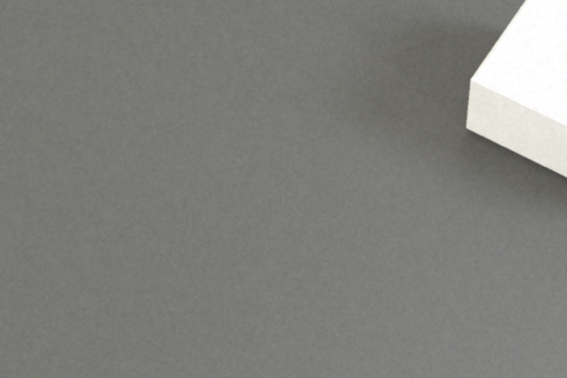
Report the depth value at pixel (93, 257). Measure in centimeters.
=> ~77.7 cm
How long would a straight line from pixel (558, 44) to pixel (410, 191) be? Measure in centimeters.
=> ~10 cm
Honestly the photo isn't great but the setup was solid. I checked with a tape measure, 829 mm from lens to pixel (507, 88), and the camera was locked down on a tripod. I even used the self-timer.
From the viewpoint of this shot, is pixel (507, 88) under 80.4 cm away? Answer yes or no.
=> no
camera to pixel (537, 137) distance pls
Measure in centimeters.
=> ~84.1 cm
